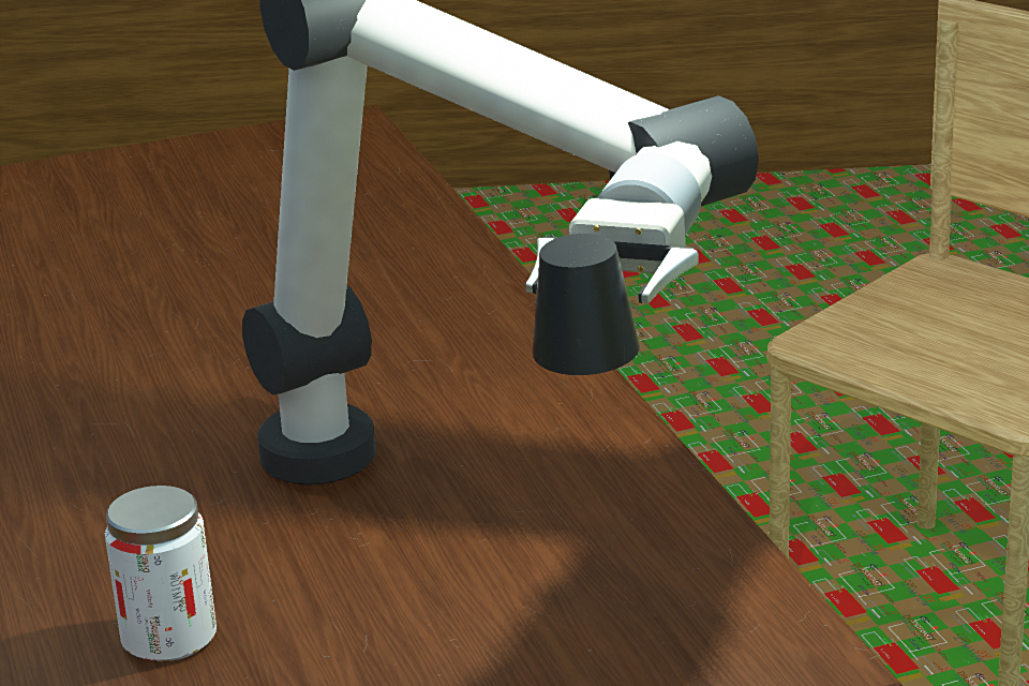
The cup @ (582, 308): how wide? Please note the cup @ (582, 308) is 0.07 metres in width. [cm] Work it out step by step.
Physical size = 7.0 cm (your figure)
So the width is 7.0 cm.
